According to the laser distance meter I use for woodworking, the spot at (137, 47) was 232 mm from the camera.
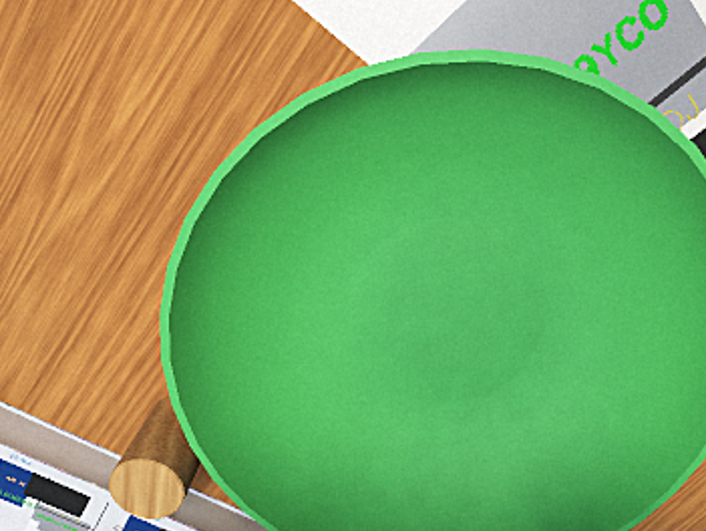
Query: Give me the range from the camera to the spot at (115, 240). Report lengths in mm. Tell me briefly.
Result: 255 mm from the camera.
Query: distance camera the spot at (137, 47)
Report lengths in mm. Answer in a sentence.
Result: It's 232 mm, as stated.
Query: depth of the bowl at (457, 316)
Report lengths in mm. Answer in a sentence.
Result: It's 252 mm away.
